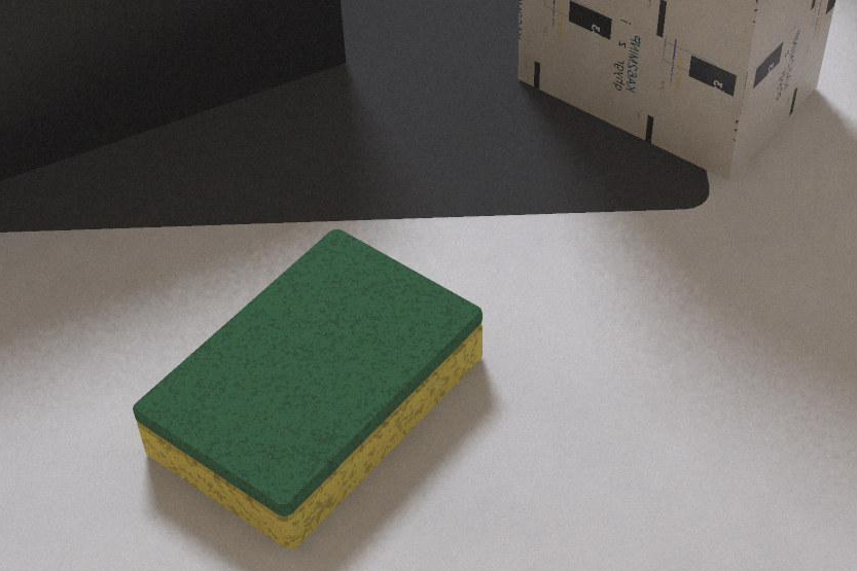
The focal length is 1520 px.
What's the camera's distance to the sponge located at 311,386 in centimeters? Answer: 49
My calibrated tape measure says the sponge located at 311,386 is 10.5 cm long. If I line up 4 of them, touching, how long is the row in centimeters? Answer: 42
